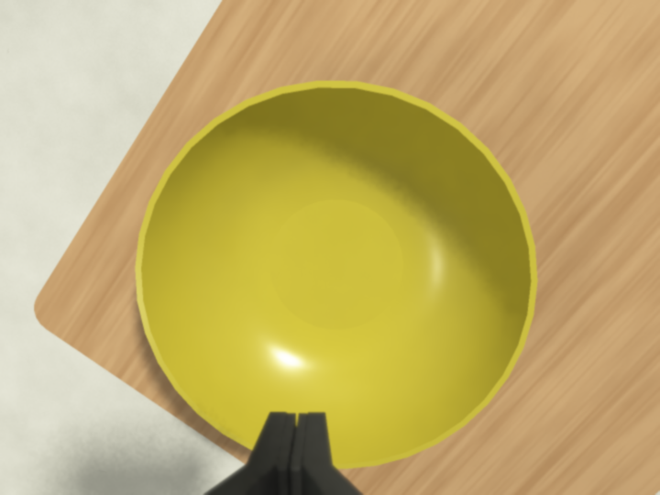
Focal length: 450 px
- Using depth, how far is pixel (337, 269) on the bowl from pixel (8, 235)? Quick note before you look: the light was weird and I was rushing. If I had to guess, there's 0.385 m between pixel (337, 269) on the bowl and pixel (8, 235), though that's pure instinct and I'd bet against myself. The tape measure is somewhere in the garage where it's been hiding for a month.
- About 0.206 m
